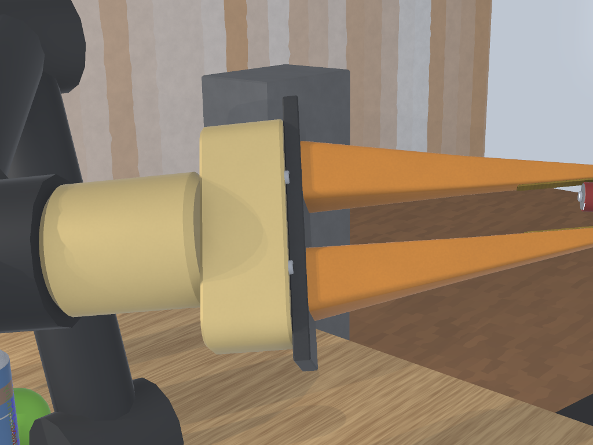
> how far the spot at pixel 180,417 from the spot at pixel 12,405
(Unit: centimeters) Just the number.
20.4
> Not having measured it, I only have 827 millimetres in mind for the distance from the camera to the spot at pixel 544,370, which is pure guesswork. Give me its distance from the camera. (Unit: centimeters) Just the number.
276.3
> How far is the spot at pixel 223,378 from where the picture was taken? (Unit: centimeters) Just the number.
95.6
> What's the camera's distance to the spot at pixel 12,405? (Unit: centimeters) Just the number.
71.8
